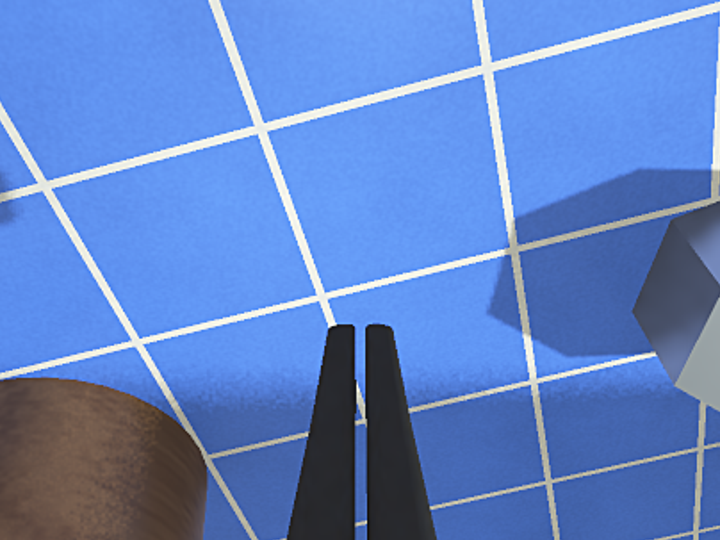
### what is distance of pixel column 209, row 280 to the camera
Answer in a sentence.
Pixel column 209, row 280 sits about 0.114 meters away.

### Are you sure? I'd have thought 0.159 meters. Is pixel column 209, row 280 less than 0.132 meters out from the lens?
Yes

